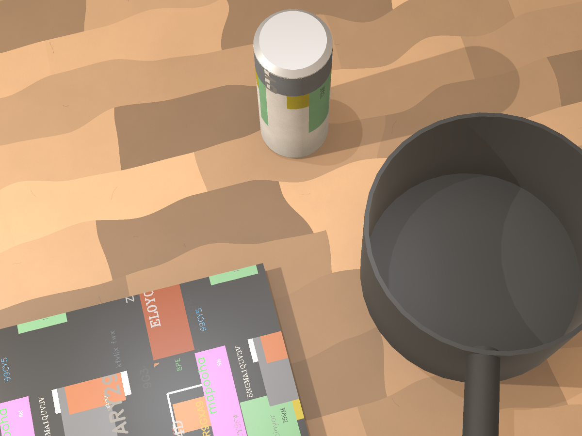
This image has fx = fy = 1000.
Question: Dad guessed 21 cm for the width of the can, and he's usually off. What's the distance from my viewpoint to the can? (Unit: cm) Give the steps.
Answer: Real size ≈ 5.1 cm
Endpoints: (256, 83), (330, 83)
Size in the image = 330 - 256 = 74 px
Distance from the camera = focal length × real size / size in the image = 1000 × 5.1 / 74 = 68.9 cm
